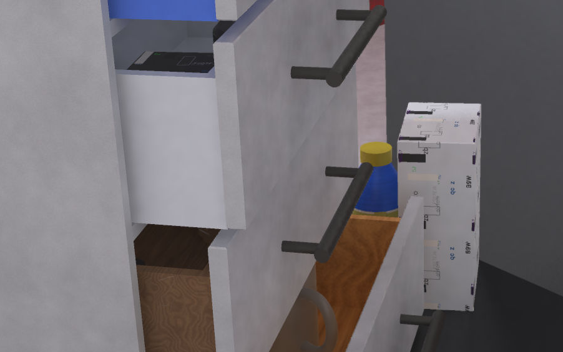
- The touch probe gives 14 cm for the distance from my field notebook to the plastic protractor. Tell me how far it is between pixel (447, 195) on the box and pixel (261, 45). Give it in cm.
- About 42 cm
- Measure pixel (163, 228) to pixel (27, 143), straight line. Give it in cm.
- About 31.1 cm
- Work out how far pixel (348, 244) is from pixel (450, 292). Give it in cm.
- About 10.9 cm
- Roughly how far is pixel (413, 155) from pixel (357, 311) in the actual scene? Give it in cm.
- About 15.4 cm
